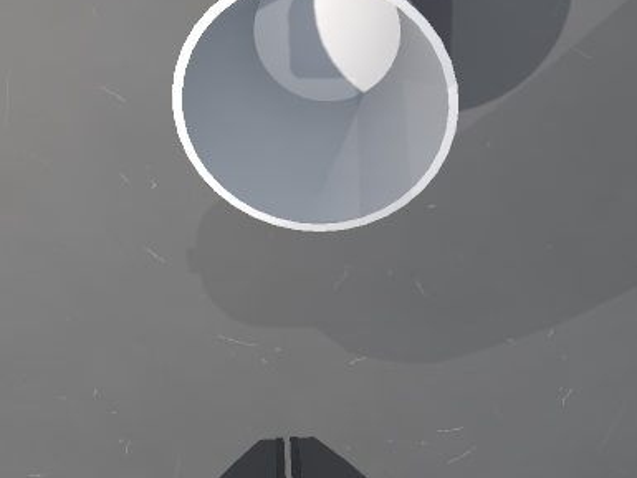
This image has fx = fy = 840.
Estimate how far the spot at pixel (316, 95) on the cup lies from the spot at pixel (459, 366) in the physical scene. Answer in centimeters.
Roughly 16.1 cm.

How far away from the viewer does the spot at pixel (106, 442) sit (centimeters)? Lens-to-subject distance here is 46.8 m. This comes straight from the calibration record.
I think there's been a mix-up: it looks like 46.8 cm, not 46.8 m.

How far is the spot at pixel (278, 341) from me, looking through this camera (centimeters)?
Roughly 42 cm.

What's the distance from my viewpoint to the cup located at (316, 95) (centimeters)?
Roughly 34.1 cm.

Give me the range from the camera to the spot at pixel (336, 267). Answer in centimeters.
Roughly 39.3 cm.

